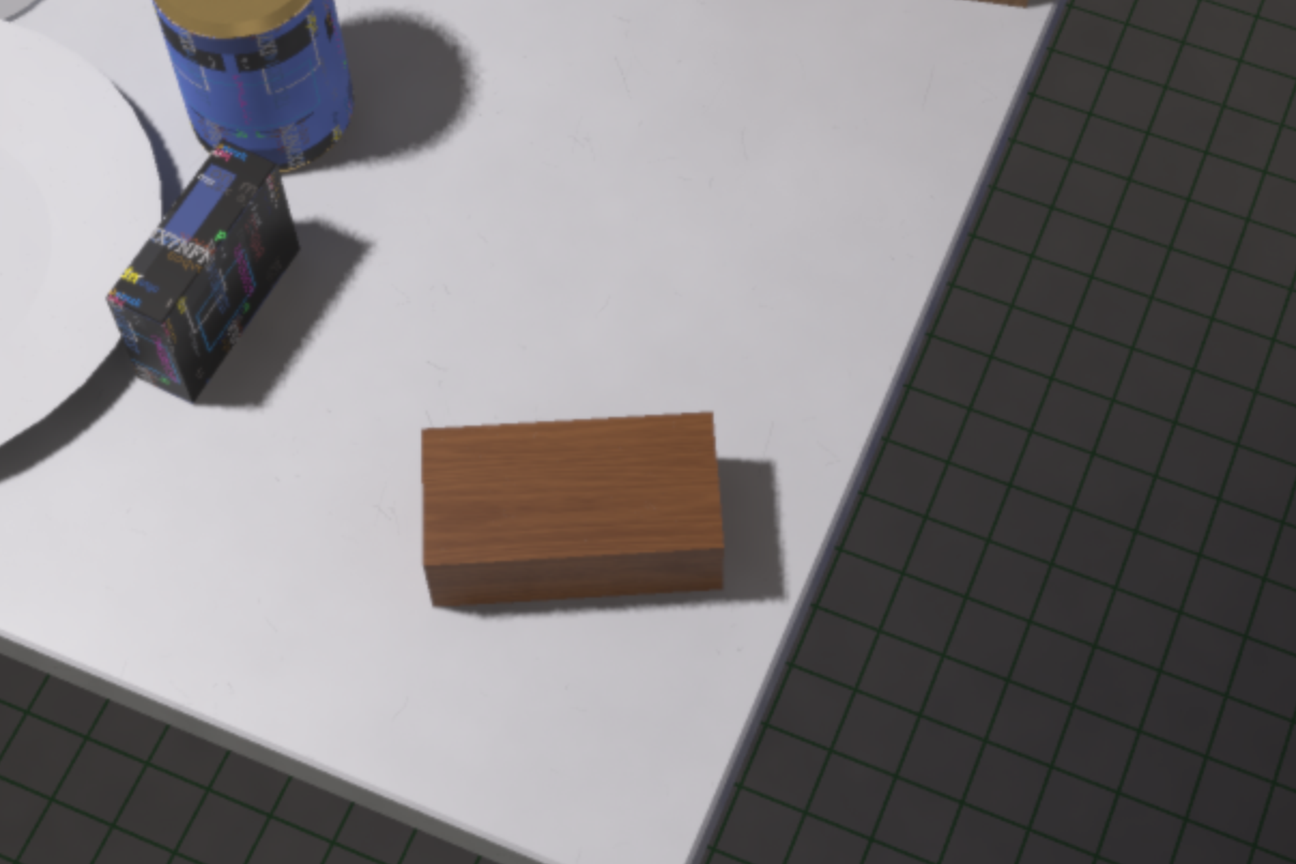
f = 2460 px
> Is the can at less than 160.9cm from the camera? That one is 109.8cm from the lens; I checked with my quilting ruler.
Yes
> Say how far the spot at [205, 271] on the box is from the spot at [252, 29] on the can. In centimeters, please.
11.1cm
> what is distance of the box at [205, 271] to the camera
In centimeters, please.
108.8cm
